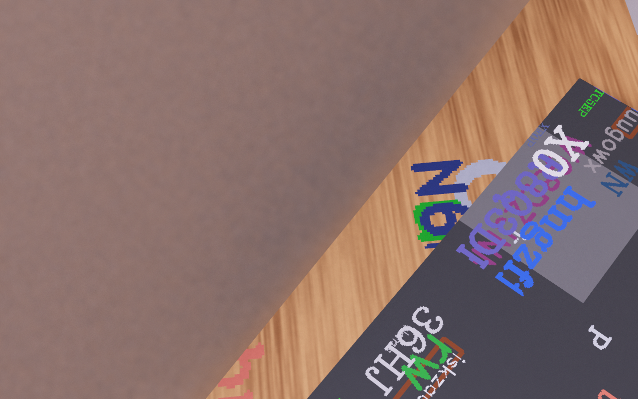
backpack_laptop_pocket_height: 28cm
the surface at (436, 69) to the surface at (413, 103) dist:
1.2cm
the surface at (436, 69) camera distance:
26.6cm
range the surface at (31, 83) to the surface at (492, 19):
19.8cm
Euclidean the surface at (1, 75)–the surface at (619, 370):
17.5cm
